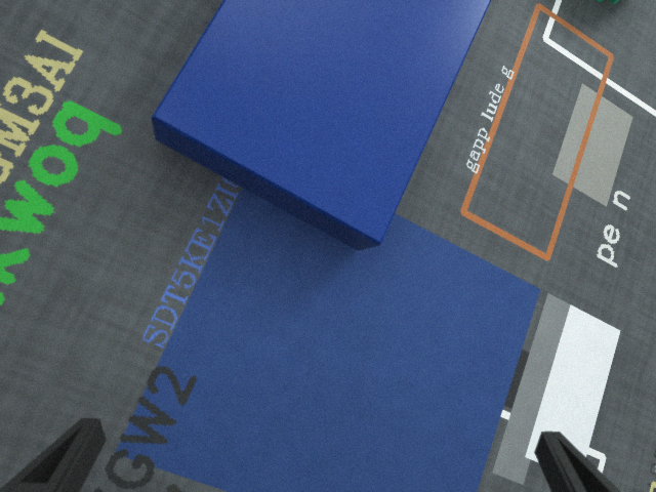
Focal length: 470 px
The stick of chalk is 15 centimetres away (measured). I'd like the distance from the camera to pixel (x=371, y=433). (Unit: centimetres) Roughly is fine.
17 centimetres.
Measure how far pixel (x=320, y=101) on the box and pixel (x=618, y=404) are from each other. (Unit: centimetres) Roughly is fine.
18 centimetres.
